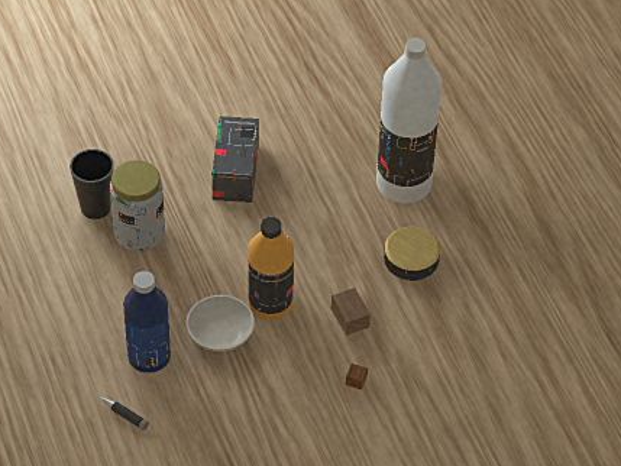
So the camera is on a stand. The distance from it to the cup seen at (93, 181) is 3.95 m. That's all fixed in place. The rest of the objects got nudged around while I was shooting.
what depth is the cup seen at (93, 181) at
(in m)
3.95 m
